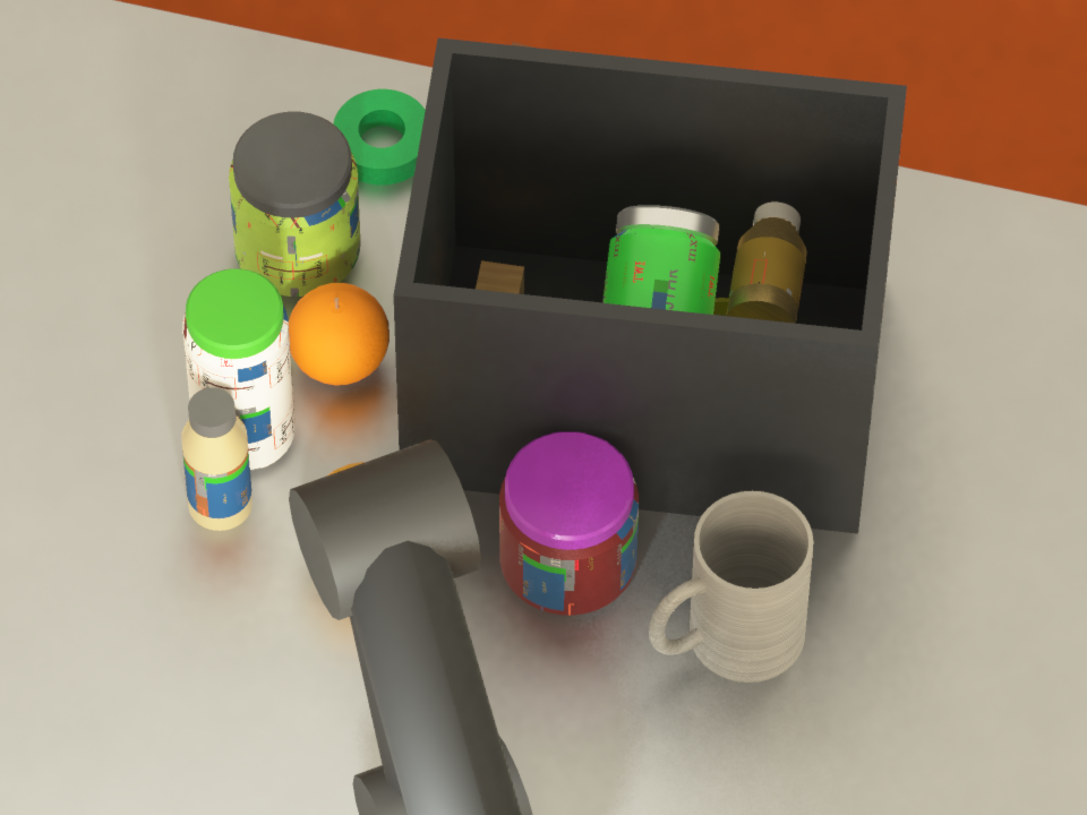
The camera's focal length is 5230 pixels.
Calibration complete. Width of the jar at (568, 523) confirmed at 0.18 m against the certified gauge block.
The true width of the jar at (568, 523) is 0.18 m.
